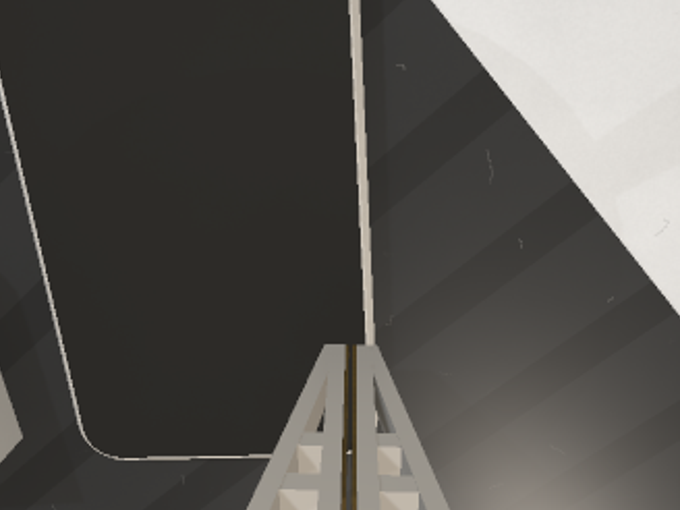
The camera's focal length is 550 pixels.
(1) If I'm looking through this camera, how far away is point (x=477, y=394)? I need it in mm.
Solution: 142 mm.
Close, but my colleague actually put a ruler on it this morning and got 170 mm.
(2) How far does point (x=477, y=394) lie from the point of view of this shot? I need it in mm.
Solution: 170 mm.
